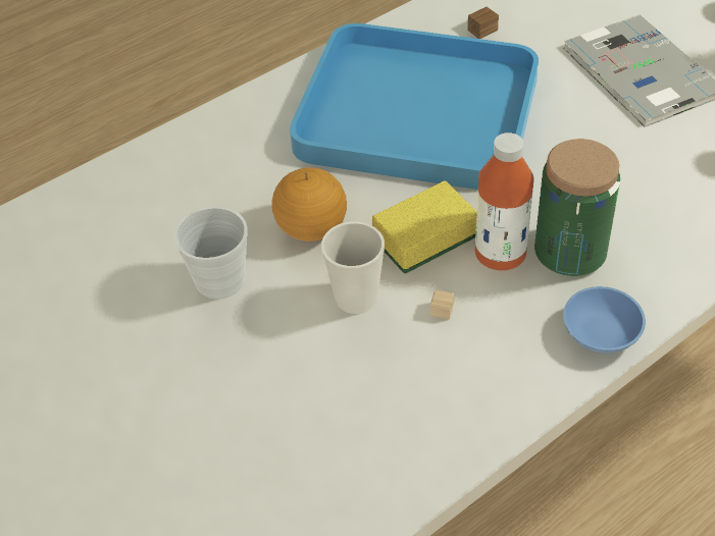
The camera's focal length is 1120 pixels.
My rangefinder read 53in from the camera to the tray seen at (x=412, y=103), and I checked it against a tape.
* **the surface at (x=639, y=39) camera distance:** 55.1in
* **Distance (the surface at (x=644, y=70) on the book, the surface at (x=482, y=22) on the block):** 8.3in
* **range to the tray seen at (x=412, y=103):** 53in
